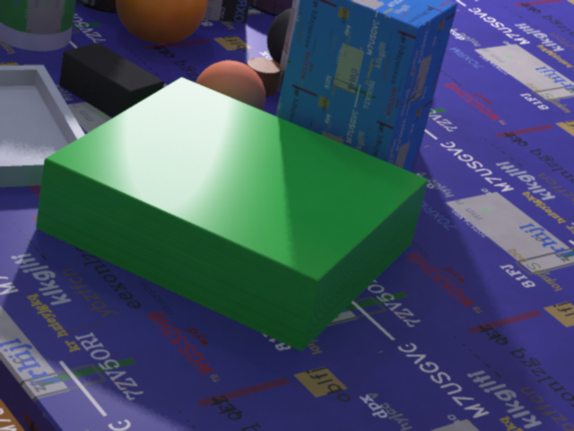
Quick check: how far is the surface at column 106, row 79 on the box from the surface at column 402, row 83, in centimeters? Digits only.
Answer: 24.6
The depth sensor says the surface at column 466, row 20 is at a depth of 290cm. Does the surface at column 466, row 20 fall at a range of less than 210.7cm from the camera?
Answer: No.
